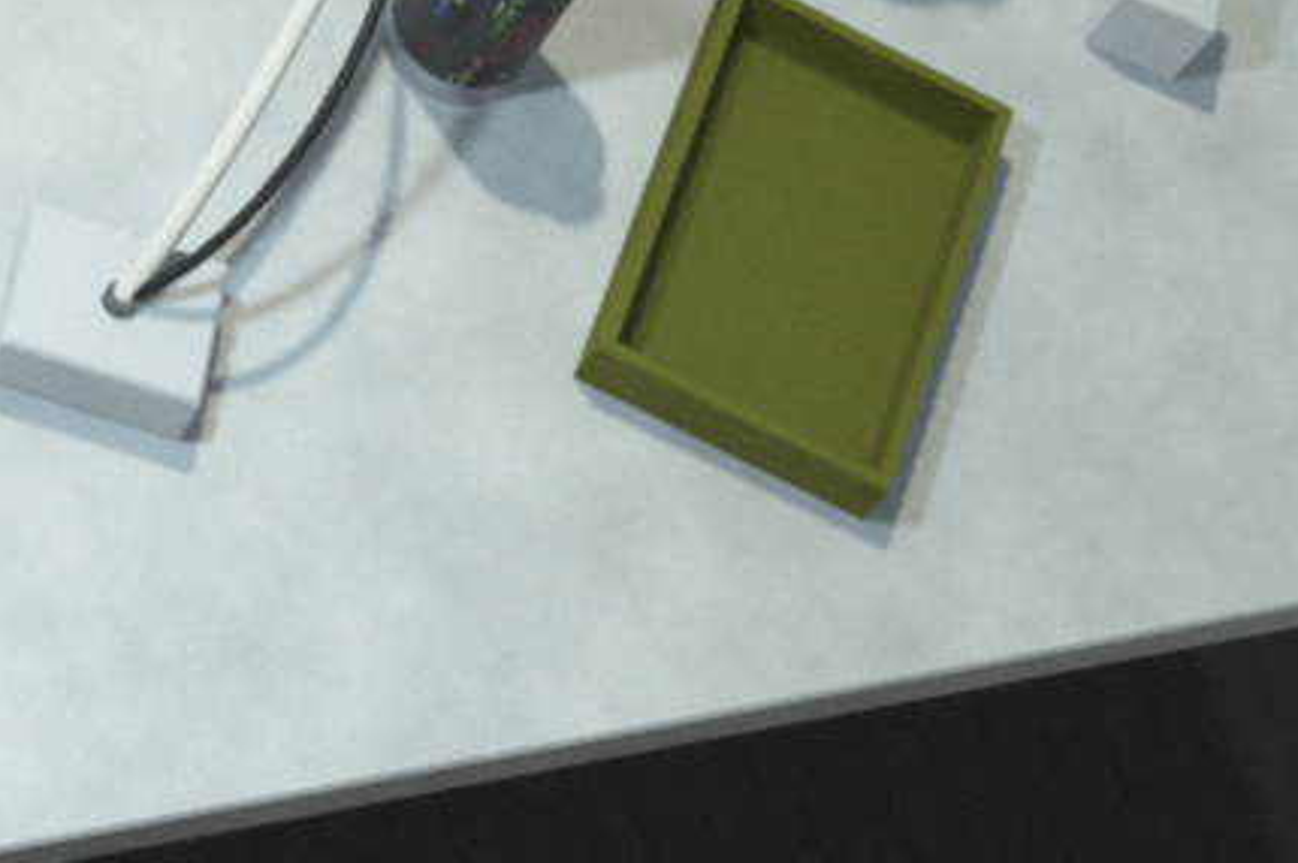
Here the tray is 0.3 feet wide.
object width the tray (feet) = 0.3
